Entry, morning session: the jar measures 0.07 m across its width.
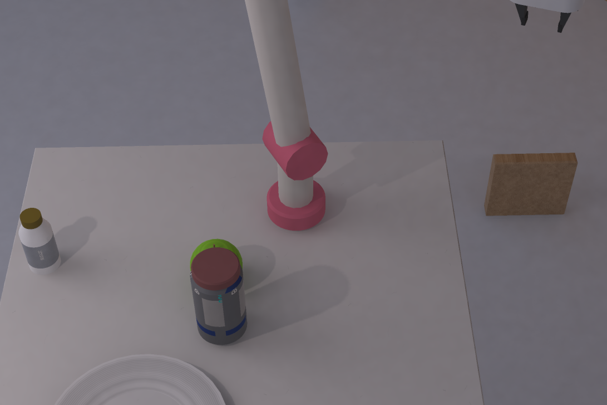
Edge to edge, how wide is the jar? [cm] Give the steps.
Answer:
Actual size = 7.0 cm (as stated)
No estimate is needed, so the answer is 7.0 cm.
